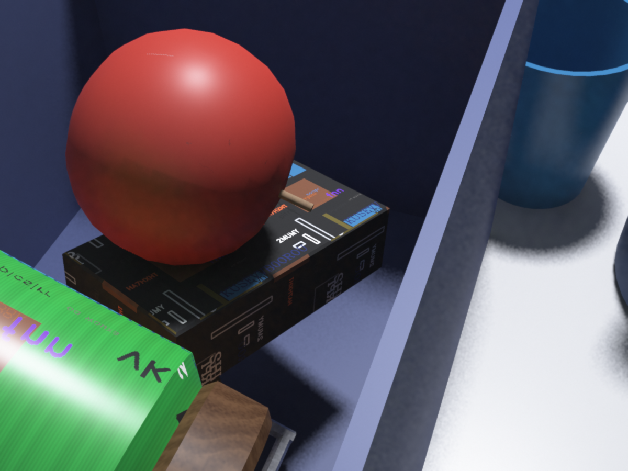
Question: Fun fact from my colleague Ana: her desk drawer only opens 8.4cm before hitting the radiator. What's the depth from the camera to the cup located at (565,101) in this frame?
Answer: 35.2cm

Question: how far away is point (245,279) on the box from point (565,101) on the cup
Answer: 18cm

